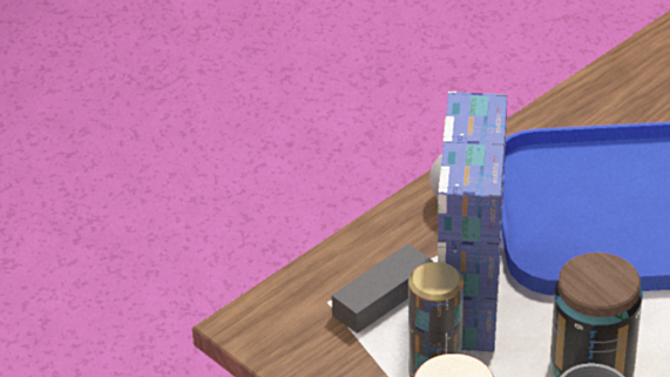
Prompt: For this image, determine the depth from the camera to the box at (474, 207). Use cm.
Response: 209

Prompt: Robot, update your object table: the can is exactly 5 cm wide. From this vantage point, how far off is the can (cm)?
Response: 206

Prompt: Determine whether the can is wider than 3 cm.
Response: Yes

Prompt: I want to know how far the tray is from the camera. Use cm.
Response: 232

